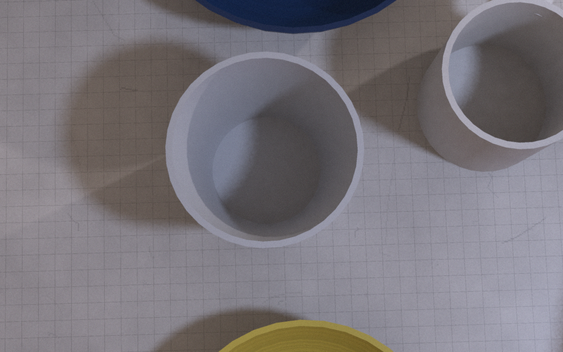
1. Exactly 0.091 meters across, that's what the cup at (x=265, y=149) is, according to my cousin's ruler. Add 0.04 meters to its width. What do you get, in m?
0.131
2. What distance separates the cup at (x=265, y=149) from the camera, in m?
0.506
